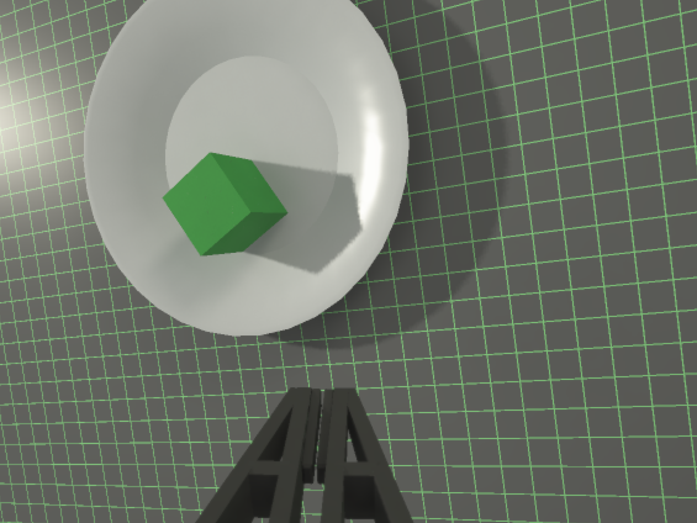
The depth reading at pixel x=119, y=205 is 26.8 cm.
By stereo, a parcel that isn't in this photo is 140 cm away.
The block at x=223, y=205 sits 22.4 cm from the camera.
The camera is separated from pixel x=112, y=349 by 29.4 cm.
